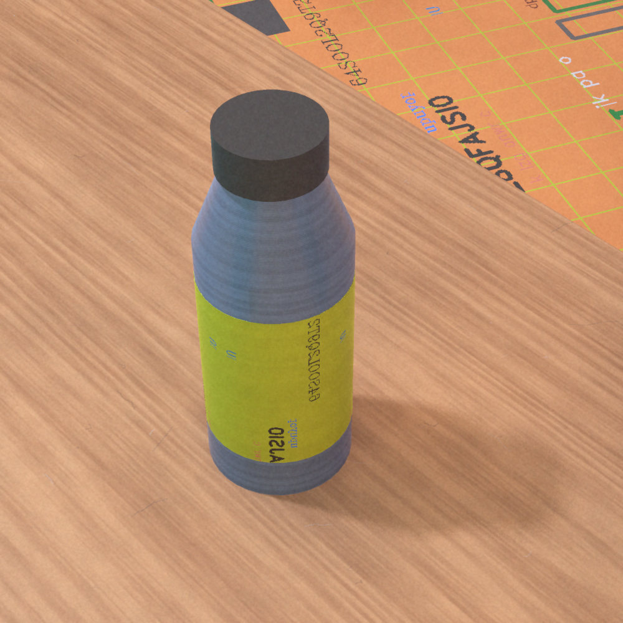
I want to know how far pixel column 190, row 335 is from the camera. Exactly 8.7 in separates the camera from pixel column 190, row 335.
8.7 in.
